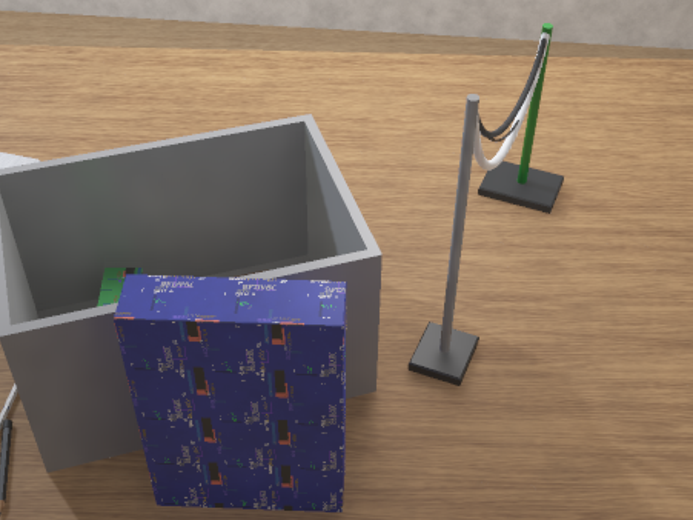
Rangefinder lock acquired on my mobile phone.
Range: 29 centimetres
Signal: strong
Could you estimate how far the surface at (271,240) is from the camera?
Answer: Its depth is about 128.8 centimetres.
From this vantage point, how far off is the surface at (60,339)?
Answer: Approximately 94.8 centimetres.
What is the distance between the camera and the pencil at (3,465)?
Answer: 106.8 centimetres from the camera.
